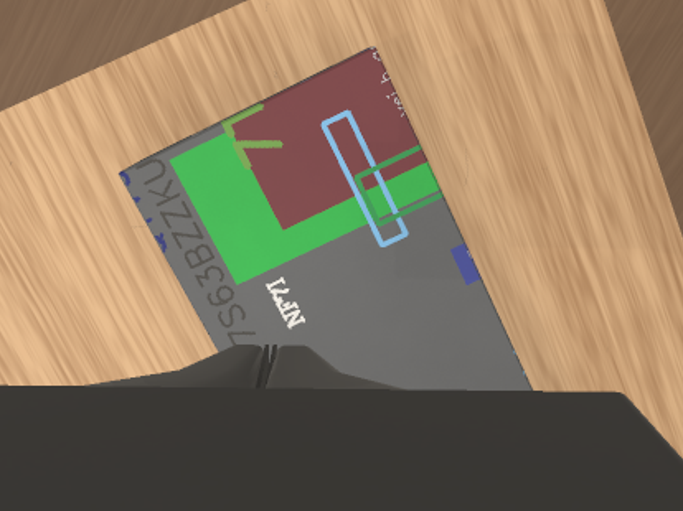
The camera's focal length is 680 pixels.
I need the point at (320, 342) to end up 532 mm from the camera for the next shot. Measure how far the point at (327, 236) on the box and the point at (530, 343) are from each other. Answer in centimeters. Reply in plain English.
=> 11.3 centimetres or so.
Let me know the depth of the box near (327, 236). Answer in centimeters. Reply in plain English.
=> Looks like 24.4 centimetres.
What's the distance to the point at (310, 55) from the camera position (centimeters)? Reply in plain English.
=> That's 26.3 centimetres.
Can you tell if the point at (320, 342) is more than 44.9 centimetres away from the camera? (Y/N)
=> N.
